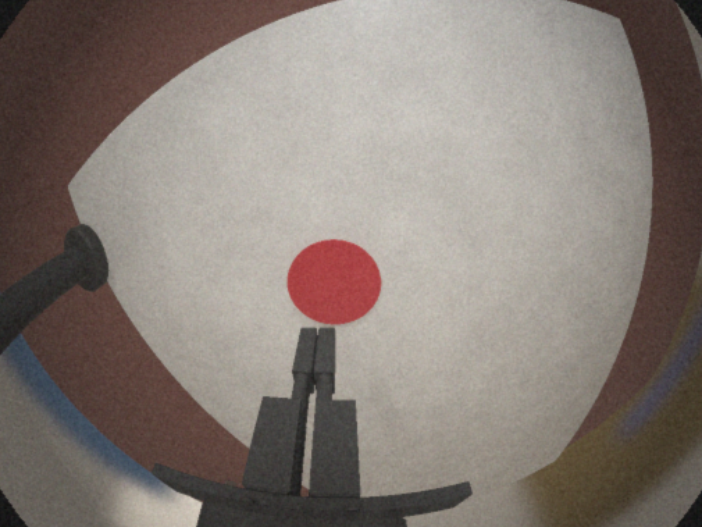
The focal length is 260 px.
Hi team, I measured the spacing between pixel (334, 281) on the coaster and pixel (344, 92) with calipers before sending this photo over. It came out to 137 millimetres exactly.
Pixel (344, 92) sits 146 millimetres from the camera.
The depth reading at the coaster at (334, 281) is 197 millimetres.
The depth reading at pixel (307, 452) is 314 millimetres.
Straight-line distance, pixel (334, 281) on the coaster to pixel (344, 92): 137 millimetres.
